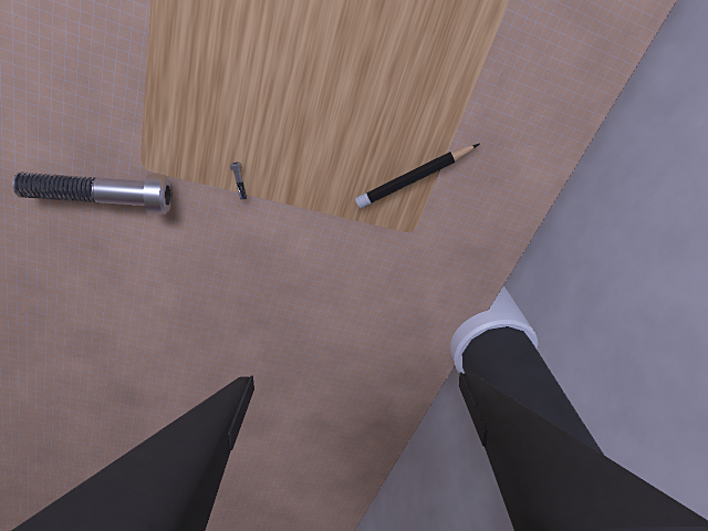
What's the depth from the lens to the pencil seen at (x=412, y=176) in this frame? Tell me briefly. Depth: 378 mm.
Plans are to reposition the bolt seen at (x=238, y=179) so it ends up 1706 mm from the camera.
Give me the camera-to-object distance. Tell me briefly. 369 mm, roughly.
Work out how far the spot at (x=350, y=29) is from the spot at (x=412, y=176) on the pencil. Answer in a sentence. I get 120 mm.
